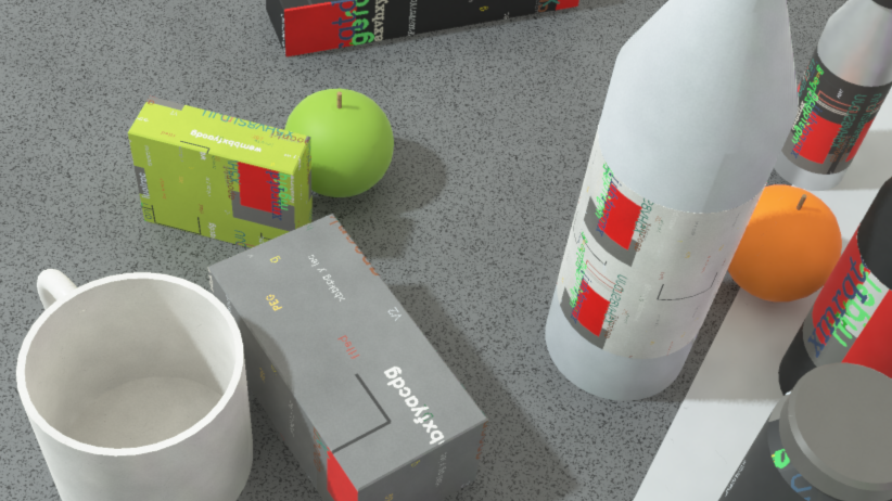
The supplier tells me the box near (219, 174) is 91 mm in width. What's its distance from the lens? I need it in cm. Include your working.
True size: about 9.1 cm (from the question)
Edge pixels: (131, 154), (310, 199)
Size in pixels = sqrt((310 - 131)^2 + (199 - 154)^2) = 185 px
Focal length: about 1160 px
Depth = focal length * true size / size in pixels = 1160 * 9.1 / 185 = 57.1 cm
